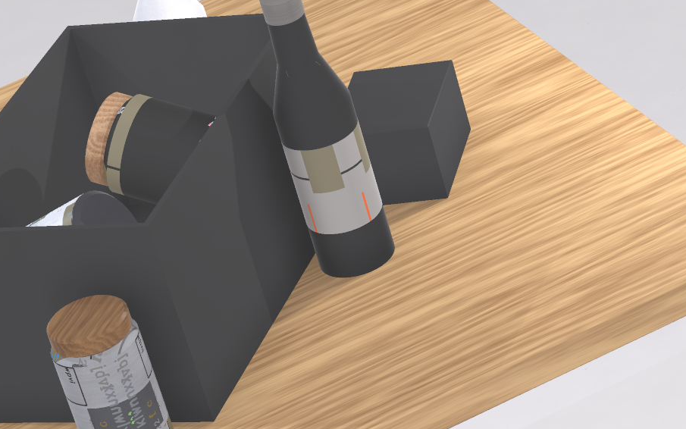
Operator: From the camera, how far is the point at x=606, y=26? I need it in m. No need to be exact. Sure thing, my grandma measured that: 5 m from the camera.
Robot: 5
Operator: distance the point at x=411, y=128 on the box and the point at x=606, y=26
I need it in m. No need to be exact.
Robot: 2.3
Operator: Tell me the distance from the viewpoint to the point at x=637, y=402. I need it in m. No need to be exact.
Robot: 4.1
